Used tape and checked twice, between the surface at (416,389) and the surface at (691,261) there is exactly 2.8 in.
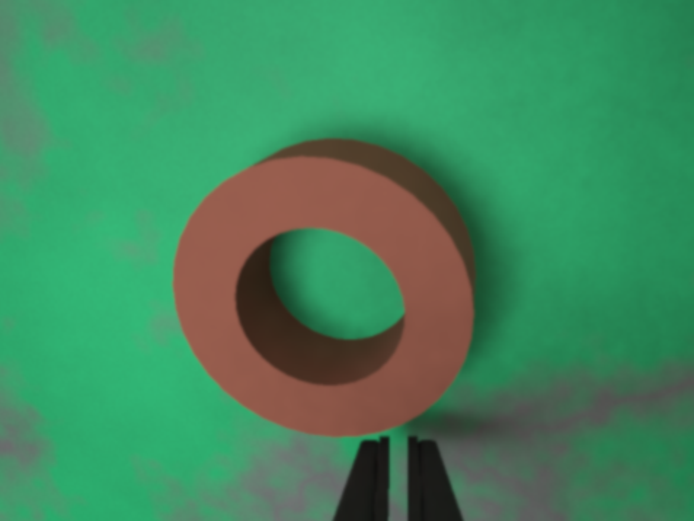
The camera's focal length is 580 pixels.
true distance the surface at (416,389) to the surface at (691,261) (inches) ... 2.8
